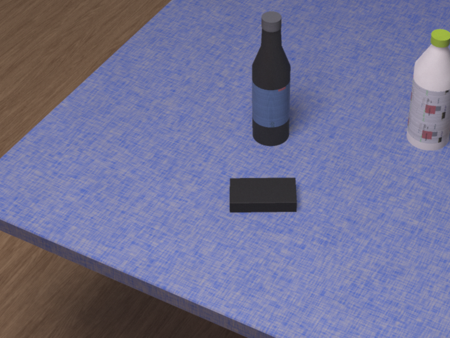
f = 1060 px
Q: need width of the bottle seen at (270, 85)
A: 0.06 m.
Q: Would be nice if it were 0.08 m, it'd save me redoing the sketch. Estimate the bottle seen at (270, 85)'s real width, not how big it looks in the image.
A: 0.06 m.
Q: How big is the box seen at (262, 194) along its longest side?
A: 0.1 m.
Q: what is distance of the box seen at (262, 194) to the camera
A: 1.6 m.
